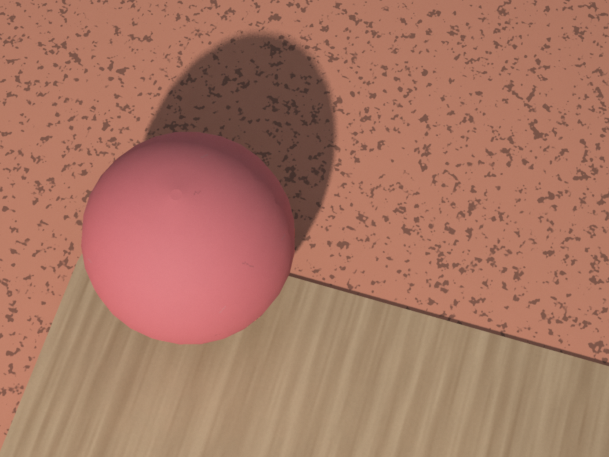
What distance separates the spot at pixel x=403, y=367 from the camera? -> Approximately 297 mm.
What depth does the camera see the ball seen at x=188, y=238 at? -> Approximately 254 mm.
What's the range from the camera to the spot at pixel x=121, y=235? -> Approximately 258 mm.
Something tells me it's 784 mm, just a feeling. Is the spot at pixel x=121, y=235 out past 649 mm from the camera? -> No.
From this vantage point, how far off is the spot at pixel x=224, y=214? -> Approximately 257 mm.
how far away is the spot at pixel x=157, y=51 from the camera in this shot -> Approximately 339 mm.
